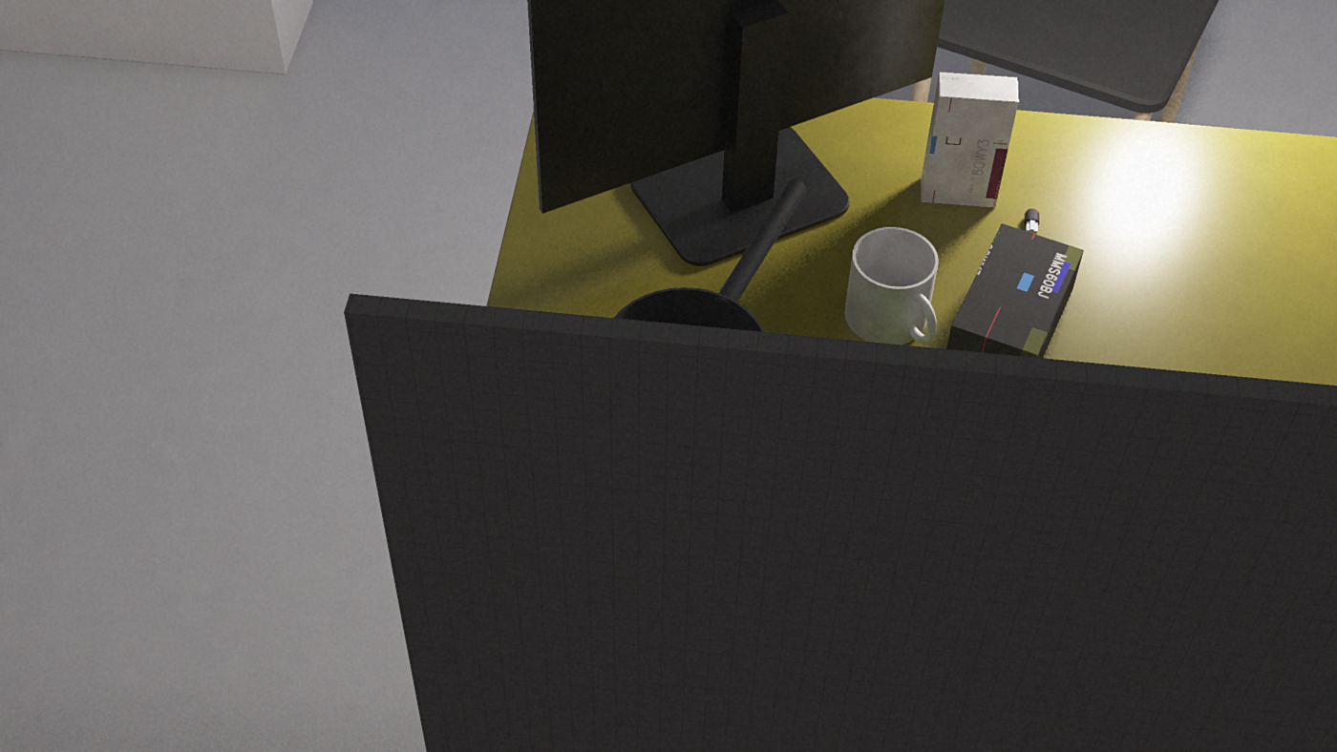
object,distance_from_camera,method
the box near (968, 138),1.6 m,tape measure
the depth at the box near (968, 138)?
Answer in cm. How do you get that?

Depth = 160.0 cm (your figure)
So the depth is 160.0 cm.
